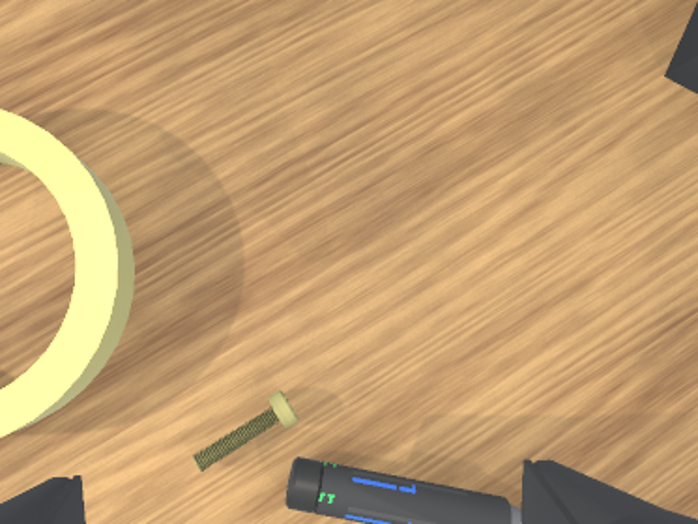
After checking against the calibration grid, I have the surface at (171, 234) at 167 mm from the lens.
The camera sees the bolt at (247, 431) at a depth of 158 mm.
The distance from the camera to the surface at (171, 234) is 167 mm.
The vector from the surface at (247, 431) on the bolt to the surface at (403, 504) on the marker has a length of 42 mm.
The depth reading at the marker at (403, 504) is 156 mm.
